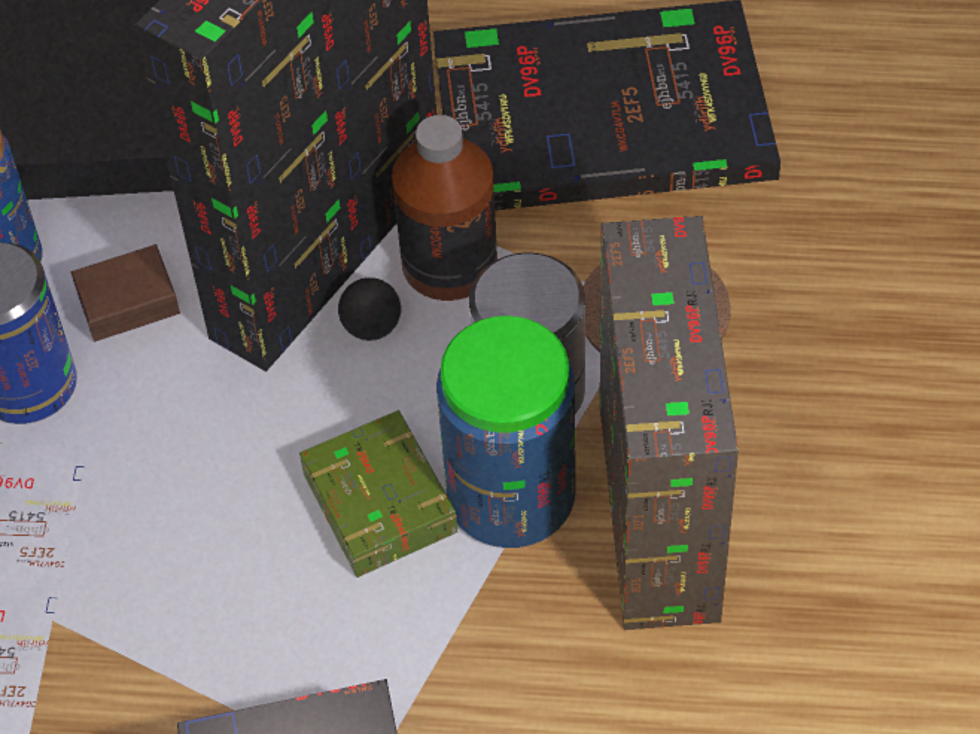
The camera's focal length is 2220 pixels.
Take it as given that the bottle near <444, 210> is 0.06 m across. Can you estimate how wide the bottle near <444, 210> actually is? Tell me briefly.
0.06 m wide.
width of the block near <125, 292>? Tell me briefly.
0.06 m
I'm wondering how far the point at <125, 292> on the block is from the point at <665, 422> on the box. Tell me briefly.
I get 0.43 m.
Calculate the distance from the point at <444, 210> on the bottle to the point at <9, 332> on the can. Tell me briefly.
It comes to 0.27 m.
